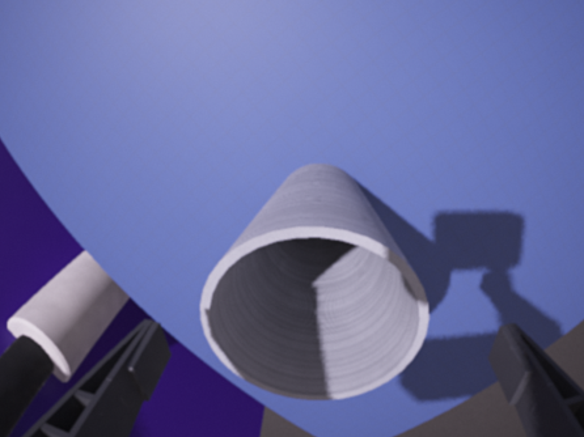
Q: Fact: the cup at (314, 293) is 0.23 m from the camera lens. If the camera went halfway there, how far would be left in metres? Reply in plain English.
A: That comes to 0.115 m.
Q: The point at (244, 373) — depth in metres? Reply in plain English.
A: The point at (244, 373) sits 0.156 m from the camera.
